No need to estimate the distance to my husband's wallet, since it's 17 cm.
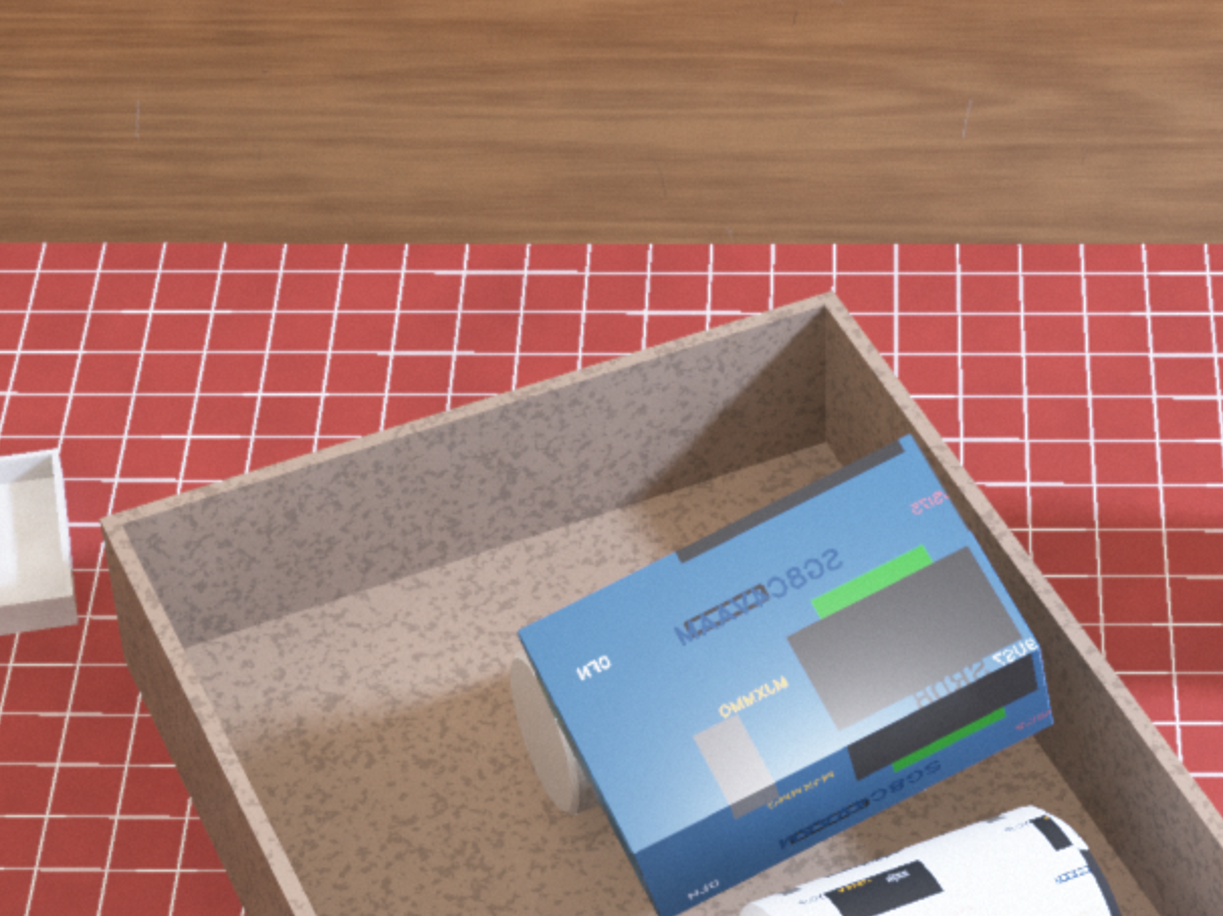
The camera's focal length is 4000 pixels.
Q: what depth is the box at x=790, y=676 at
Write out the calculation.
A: Physical size ≈ 15.3 cm
Endpoints: (588, 778), (994, 571)
Apparent size = sqrt((994 - 588)^2 + (778 - 571)^2) = 456 px
Distance from the camera = focal length * physical size / apparent size = 4000 * 15.3 / 456 = 134.2 cm
